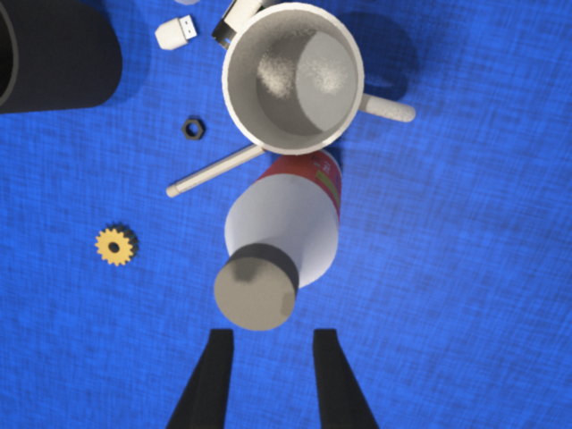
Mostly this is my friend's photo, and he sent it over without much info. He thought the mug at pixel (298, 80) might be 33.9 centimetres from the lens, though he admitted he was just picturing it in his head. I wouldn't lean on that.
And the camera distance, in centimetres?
~27.7 centimetres.
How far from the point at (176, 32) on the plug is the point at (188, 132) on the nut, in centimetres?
~7.3 centimetres.
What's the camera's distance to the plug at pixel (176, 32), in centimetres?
~27.5 centimetres.
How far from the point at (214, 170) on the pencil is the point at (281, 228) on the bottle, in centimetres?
~16.6 centimetres.
